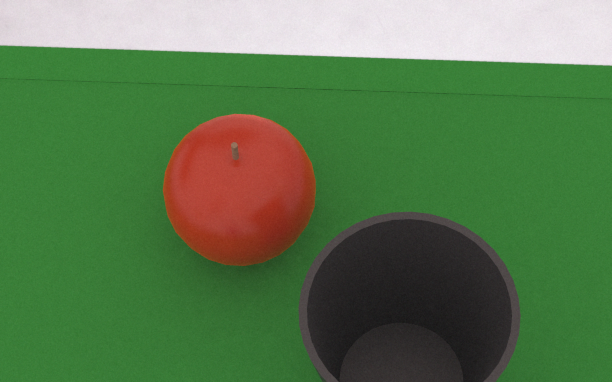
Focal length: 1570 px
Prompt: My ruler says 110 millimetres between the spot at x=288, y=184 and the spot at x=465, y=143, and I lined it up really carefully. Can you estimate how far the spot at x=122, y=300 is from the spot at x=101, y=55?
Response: About 130 millimetres

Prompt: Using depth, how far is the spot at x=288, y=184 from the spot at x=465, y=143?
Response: 110 millimetres

